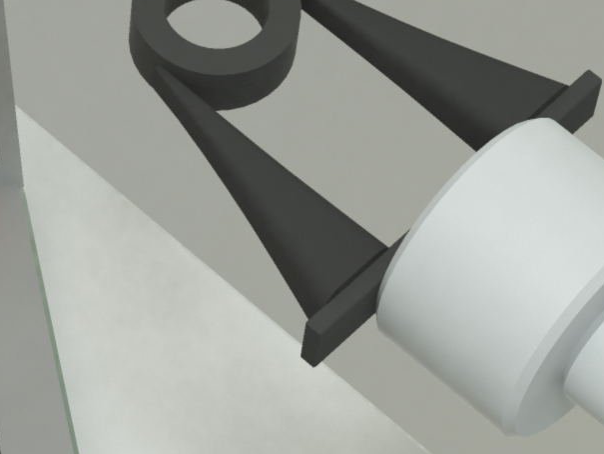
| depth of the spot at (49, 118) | 241.5 cm |
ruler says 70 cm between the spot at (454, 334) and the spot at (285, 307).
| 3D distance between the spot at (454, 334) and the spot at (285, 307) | 70 cm |
